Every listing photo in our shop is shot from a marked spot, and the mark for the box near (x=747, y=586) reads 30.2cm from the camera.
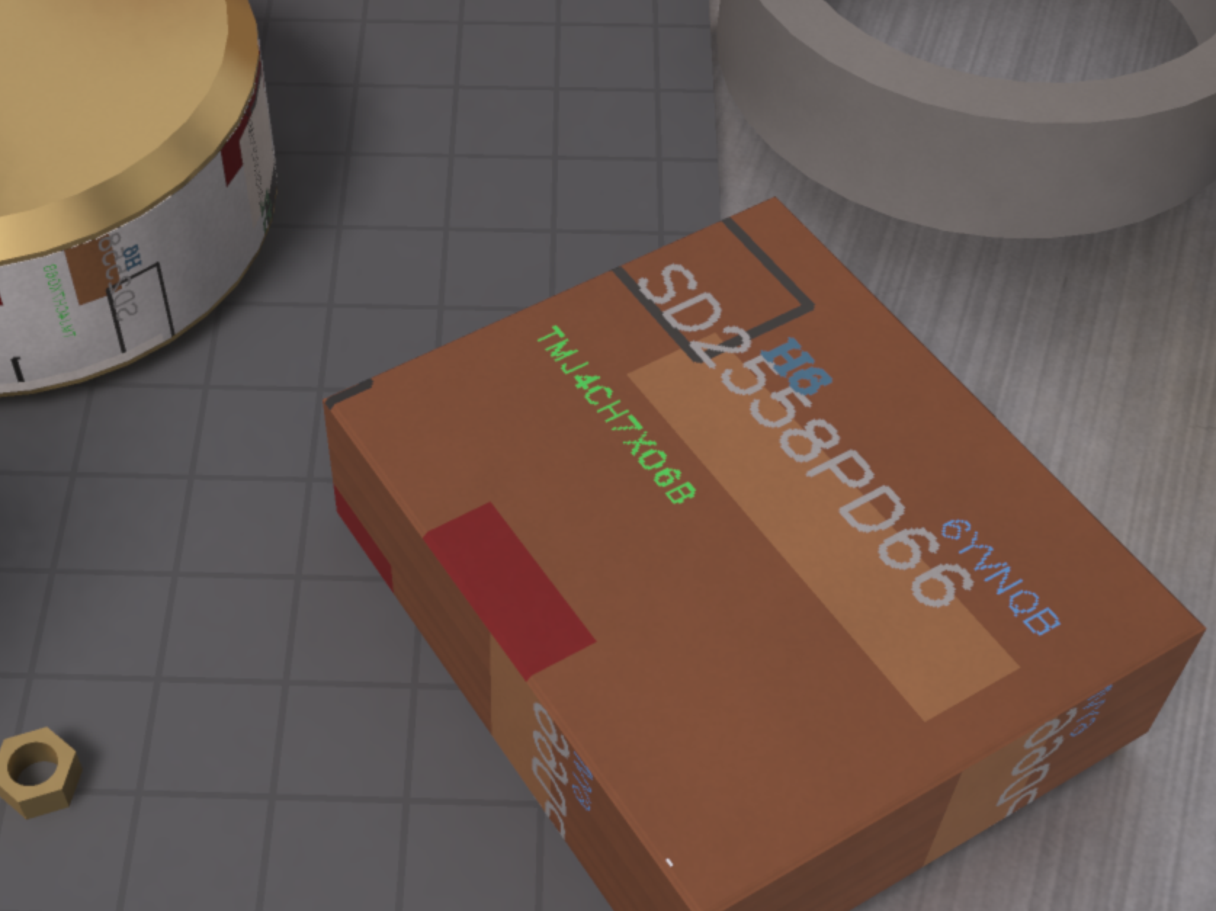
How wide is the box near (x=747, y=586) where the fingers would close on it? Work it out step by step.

Depth ≈ 30.2 cm (from the question)
Edge pixels: (491, 735), (976, 398)
Size in pixels = sqrt((976 - 491)^2 + (735 - 398)^2) = 591 px
Focal length ≈ 1820 px
Real size = depth * size in pixels / focal length = 30.2 * 591 / 1820 = 9.8 cm
